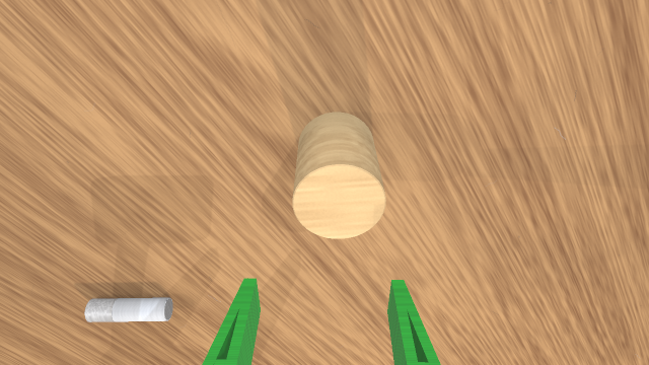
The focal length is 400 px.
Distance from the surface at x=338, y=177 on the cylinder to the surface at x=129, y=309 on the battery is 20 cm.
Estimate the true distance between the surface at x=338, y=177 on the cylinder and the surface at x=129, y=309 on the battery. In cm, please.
20 cm
